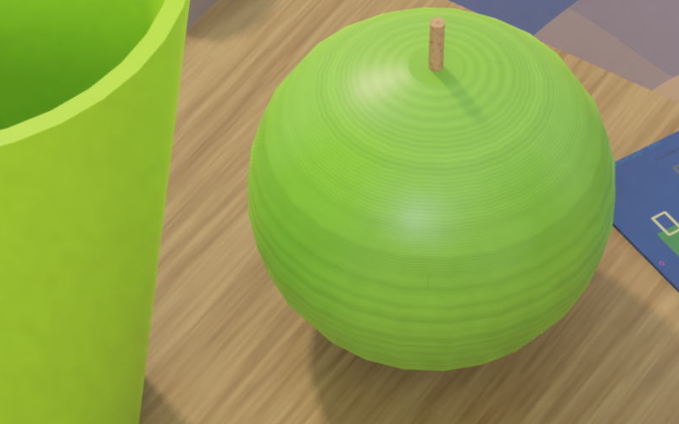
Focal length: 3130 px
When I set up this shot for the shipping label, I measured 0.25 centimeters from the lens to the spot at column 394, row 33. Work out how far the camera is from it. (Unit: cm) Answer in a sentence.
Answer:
About 53.1 centimeters, going by the photo. Is 0.25 centimeters a typo?
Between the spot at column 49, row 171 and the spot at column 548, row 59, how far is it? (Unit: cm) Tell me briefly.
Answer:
Straight line: 11.4 centimeters.
